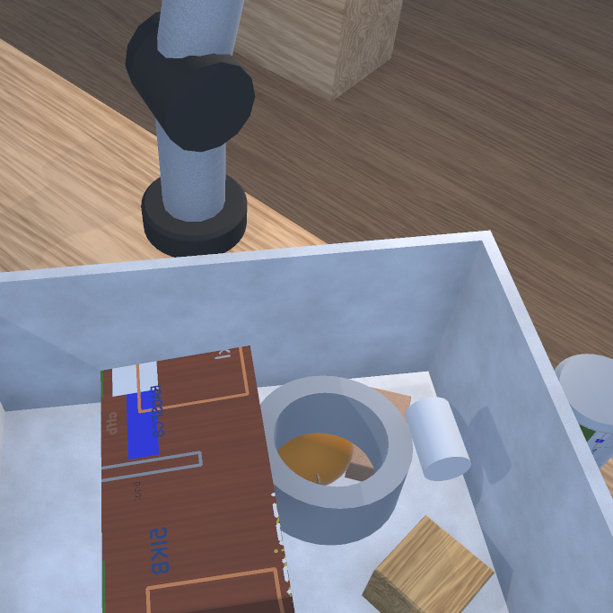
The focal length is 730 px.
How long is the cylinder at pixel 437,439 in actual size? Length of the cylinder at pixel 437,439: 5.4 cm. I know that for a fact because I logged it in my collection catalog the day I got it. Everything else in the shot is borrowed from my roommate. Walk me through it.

Actual span = 5.4 cm, as given
No estimate is needed, so the answer is 5.4 cm.
